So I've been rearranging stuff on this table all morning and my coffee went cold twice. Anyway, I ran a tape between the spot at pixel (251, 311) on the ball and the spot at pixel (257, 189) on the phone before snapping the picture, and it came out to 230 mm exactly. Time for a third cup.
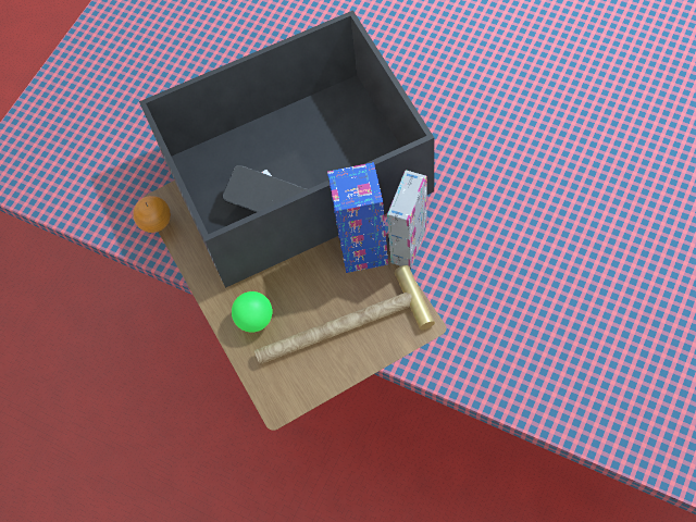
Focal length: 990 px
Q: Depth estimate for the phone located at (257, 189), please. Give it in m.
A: 1.69 m.
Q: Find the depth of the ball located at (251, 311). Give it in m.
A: 1.58 m.
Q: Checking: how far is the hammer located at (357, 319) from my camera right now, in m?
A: 1.61 m.
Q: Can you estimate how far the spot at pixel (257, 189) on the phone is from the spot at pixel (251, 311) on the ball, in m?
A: 0.23 m.
